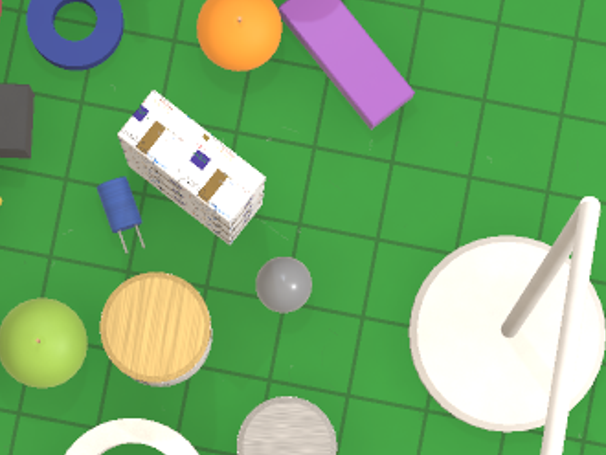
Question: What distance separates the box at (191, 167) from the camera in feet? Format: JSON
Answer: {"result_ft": 4.9}

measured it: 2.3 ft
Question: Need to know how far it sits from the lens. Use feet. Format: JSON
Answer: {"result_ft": 2.3}

